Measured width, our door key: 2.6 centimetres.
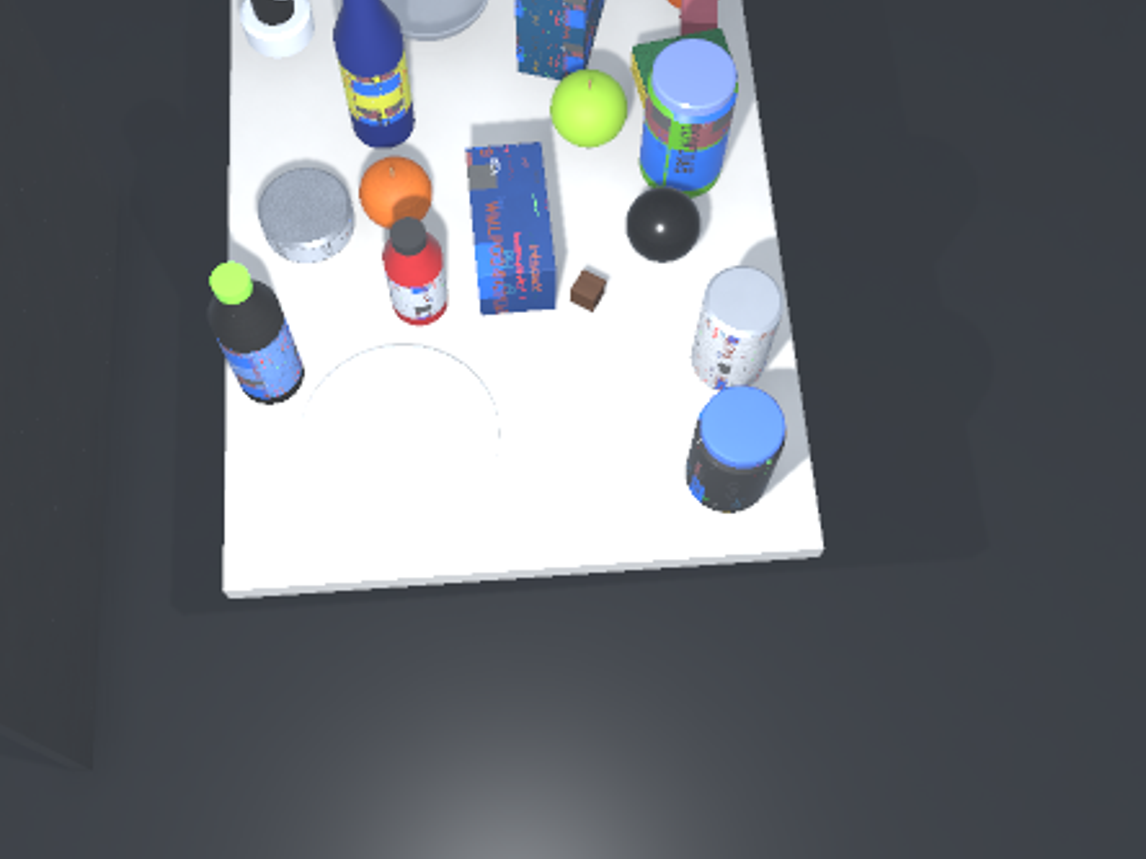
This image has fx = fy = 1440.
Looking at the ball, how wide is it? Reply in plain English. The ball has a width of 6.4 centimetres.
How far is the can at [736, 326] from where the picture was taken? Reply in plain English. Measured from the camera, the can at [736, 326] is 117.1 centimetres away.
